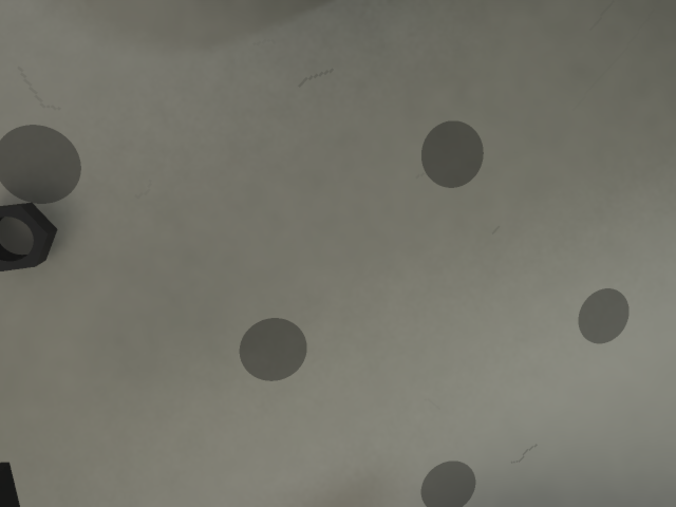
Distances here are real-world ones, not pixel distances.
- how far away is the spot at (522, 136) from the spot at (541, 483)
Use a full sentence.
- In the real scene, the spot at (541, 483) and the spot at (522, 136) are separated by 0.077 metres, point to point.
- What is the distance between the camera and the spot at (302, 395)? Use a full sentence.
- The distance between the lens and the spot at (302, 395) is 0.106 metres.
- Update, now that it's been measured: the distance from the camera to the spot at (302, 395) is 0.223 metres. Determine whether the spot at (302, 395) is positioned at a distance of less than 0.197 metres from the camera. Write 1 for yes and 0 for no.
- 0
